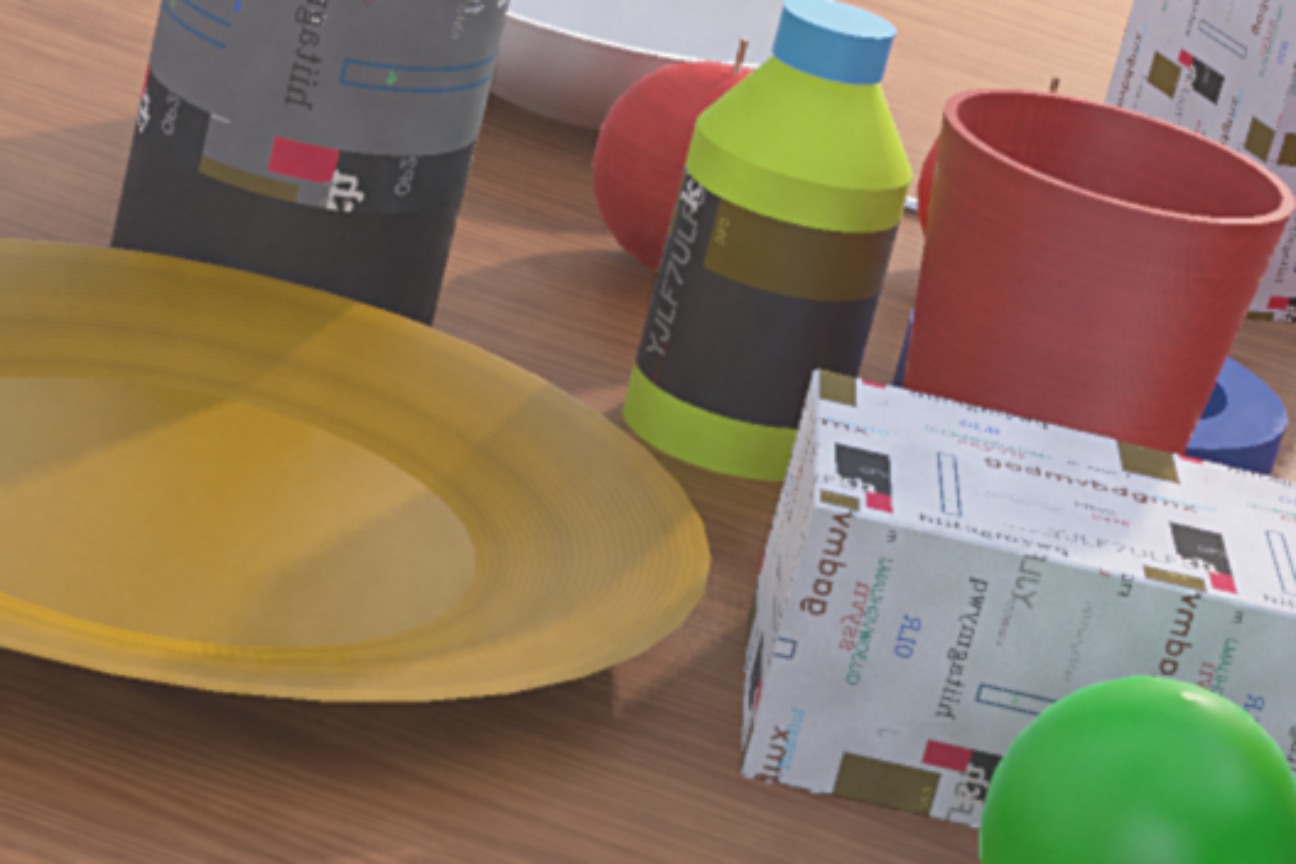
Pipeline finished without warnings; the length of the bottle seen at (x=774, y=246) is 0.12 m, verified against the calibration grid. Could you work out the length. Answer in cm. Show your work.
Actual size ≈ 12.0 cm (your figure)
So the length is 12.0 cm.
